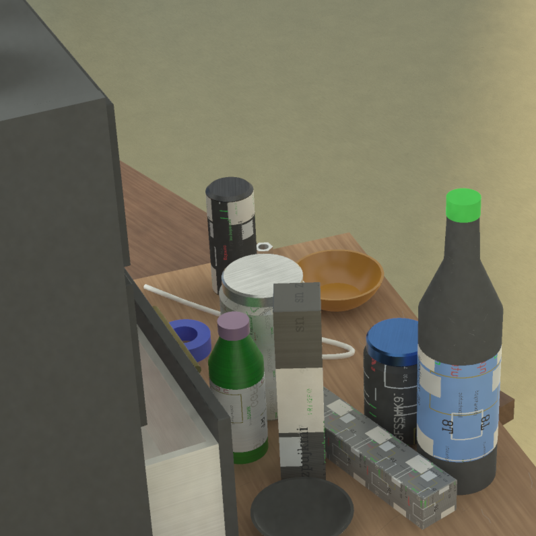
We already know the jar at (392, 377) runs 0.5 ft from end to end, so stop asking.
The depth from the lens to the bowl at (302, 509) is 6.6 ft.
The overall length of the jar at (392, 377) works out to 0.5 ft.
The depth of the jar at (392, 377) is 6.7 ft.
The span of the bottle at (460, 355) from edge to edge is 0.3 ft.
